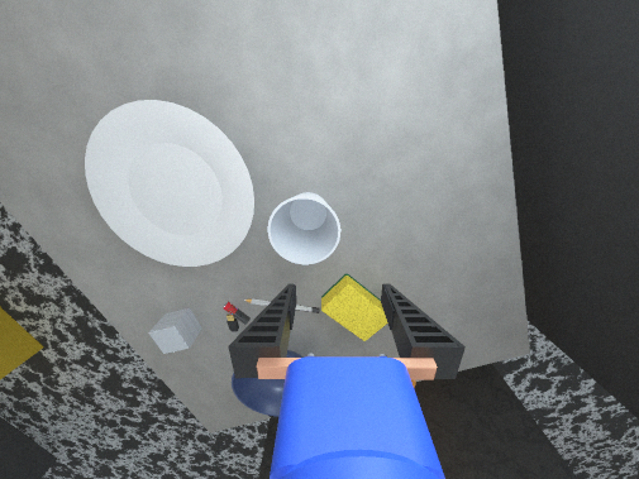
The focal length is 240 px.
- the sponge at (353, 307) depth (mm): 385
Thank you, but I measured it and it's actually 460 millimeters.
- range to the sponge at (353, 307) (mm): 460
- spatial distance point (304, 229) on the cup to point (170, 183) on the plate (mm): 241
